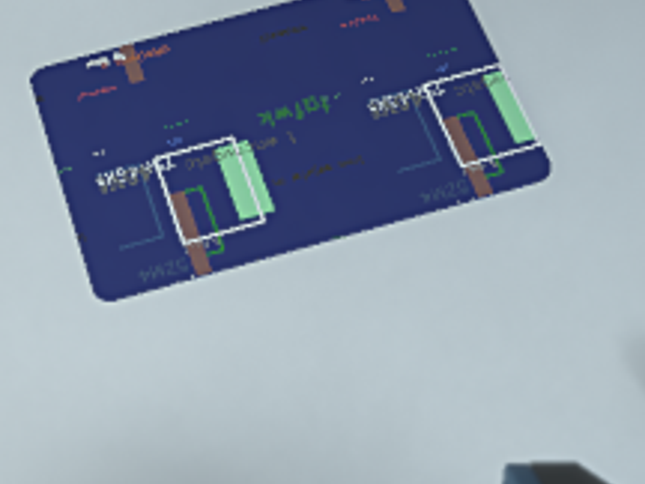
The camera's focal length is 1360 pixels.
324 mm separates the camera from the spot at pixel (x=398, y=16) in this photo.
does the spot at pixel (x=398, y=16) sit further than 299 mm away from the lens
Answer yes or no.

Yes

